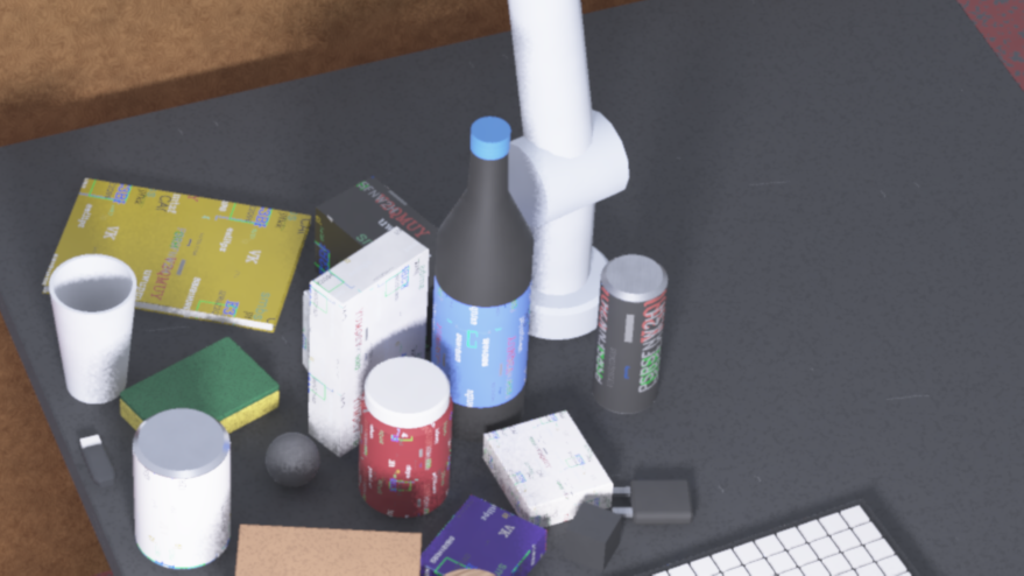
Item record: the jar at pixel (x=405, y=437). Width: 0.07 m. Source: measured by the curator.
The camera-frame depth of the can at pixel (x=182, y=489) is 3.17 m.
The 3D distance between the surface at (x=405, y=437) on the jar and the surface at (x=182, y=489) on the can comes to 0.18 m.
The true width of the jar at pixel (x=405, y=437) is 0.07 m.
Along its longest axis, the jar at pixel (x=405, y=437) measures 0.13 m.
